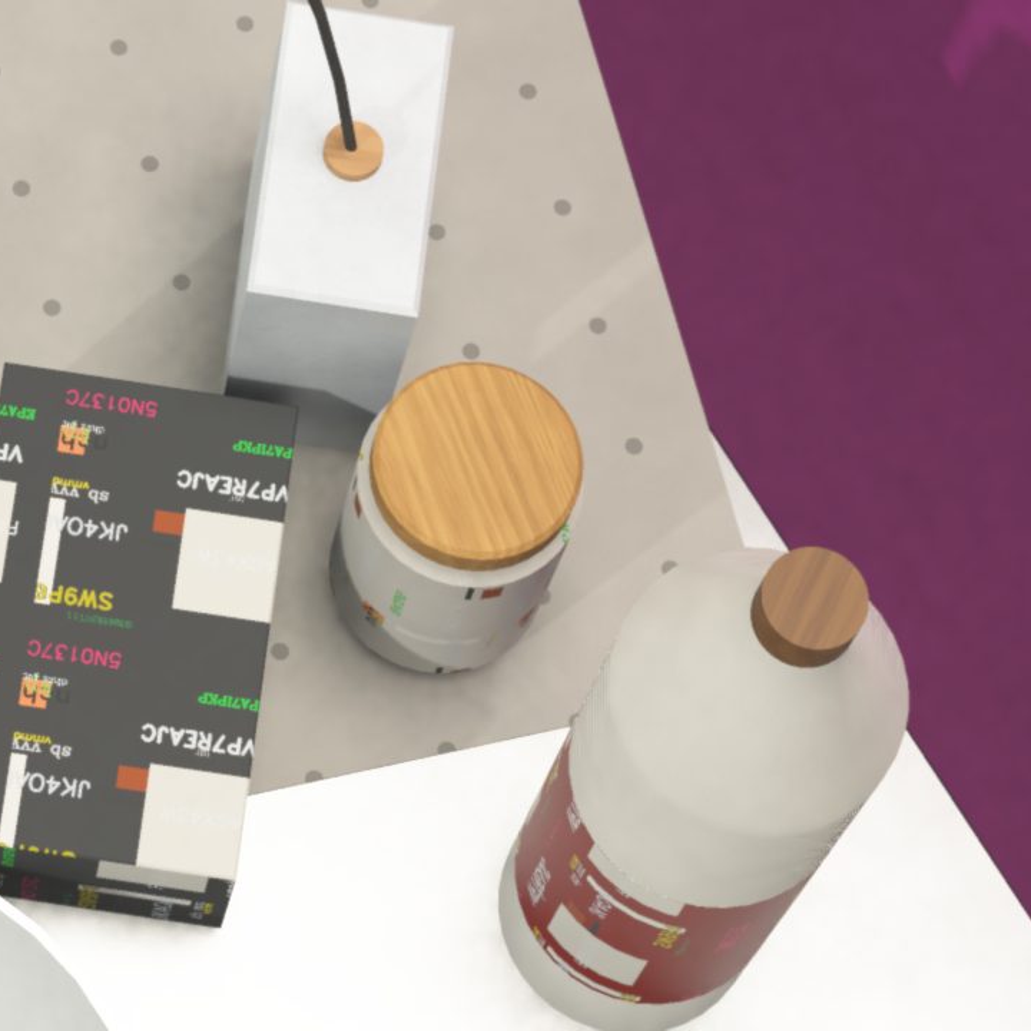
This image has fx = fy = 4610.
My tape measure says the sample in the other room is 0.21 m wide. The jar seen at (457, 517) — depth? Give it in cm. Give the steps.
True span ≈ 7.3 cm
Opposite edges: (354, 471), (558, 562)
Span in the image = √((558 - 354)² + (562 - 471)²) = 223 px
Depth = focal length × true span / span in the image = 4610 × 7.3 / 223 = 150.9 cm
